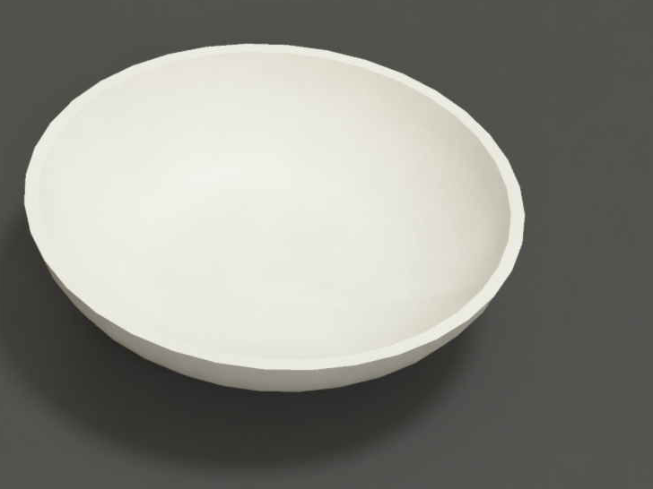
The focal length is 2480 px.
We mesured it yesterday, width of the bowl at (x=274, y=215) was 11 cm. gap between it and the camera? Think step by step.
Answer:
Real span = 11.0 cm (from the question)
Opposite edges: (26, 209), (523, 226)
Span in the image = sqrt((523 - 26)^2 + (226 - 209)^2) = 497 px
Distance from the camera = focal length * real span / span in the image = 2480 * 11.0 / 497 = 54.9 cm
